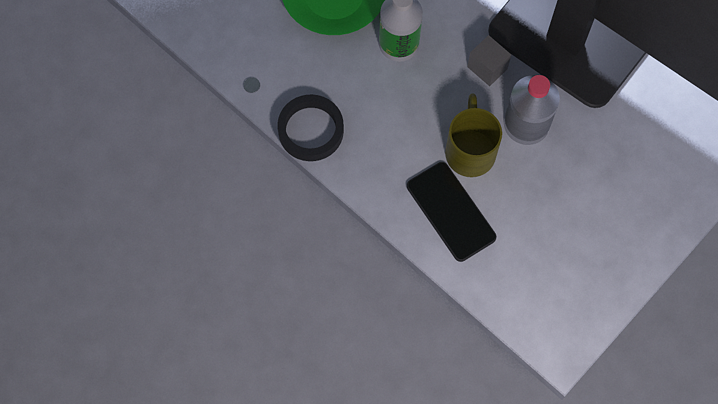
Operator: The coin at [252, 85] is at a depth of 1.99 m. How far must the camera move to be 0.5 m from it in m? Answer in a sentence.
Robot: That comes to 1.49 m.
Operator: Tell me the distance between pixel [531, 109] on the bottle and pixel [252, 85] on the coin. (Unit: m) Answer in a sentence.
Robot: The direct distance between pixel [531, 109] on the bottle and pixel [252, 85] on the coin works out to 0.43 m.
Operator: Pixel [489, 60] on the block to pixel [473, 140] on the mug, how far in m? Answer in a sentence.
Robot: The Euclidean distance from pixel [489, 60] on the block to pixel [473, 140] on the mug measures 0.12 m.
